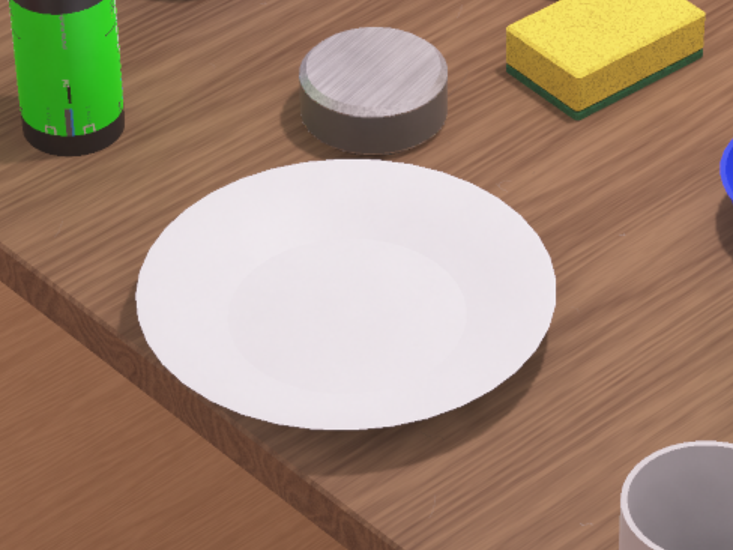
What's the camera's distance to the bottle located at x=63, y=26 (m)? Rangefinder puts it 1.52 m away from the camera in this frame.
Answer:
1.52 m
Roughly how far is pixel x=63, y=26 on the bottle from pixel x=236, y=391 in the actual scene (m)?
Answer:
0.21 m
